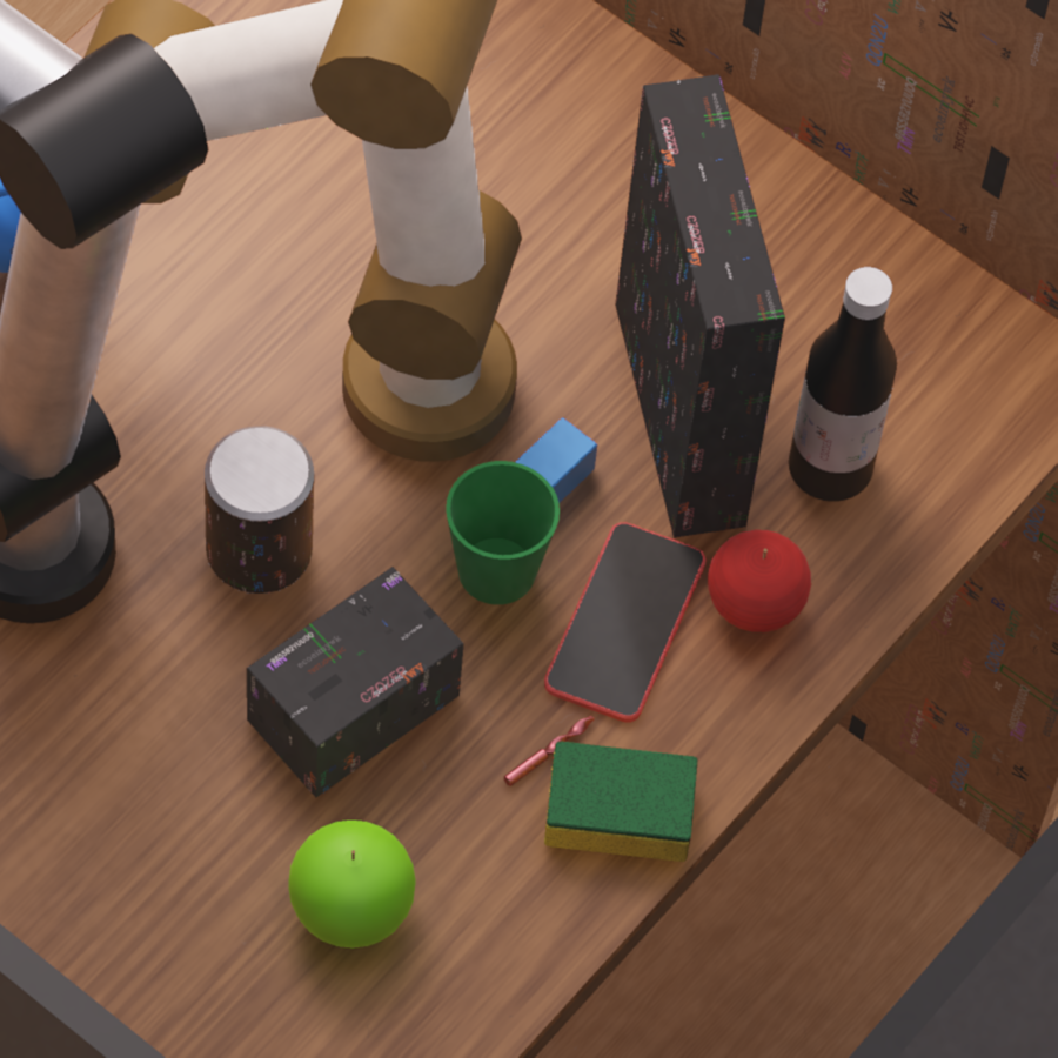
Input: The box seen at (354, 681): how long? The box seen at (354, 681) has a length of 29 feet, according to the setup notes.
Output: I think there's been a mix-up: it looks like 0.5 feet, not 29 feet.
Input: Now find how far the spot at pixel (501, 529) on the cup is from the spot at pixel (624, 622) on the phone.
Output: ~0.4 feet
